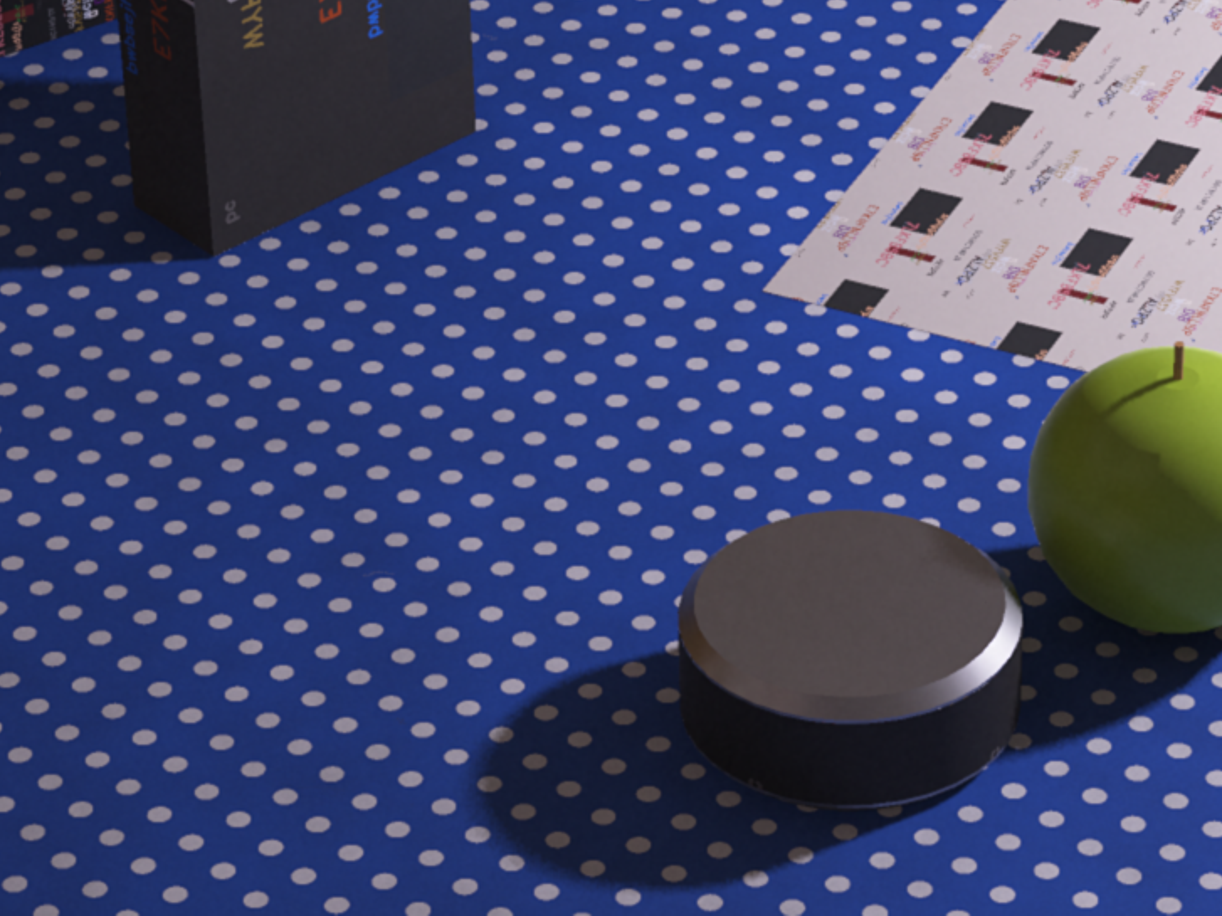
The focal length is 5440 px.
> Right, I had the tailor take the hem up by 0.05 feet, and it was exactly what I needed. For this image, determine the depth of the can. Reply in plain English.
In camera coordinates, the can has a depth of 4.3 feet.
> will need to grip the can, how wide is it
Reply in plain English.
Measured across, the can comes to 0.3 feet.
